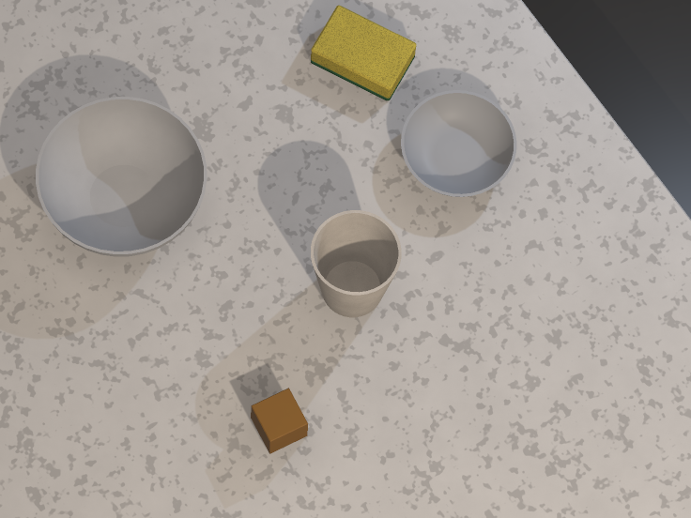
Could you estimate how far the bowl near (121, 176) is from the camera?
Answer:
Roughly 9 feet
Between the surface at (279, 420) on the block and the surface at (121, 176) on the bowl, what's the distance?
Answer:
Roughly 1 foot
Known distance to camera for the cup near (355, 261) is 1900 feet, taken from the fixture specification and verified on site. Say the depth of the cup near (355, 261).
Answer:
1900 feet can't be right. It looks like about 9 feet.
